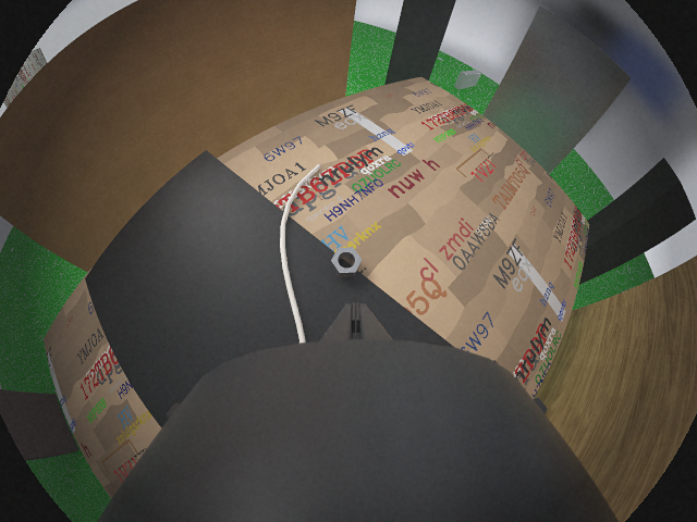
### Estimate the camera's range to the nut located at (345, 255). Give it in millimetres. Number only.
235

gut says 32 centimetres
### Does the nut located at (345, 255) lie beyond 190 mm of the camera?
yep

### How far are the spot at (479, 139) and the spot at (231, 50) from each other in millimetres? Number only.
547

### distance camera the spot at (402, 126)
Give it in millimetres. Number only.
337

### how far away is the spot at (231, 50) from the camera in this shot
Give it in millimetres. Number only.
319

